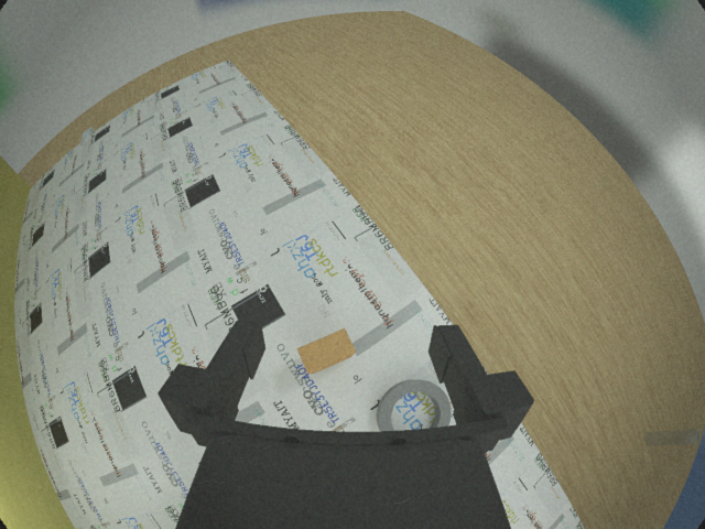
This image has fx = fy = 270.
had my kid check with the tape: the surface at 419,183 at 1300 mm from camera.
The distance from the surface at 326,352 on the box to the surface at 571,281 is 1529 mm.
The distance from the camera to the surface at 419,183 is 1300 mm.
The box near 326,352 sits 240 mm from the camera.
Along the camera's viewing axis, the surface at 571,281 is 1148 mm out.
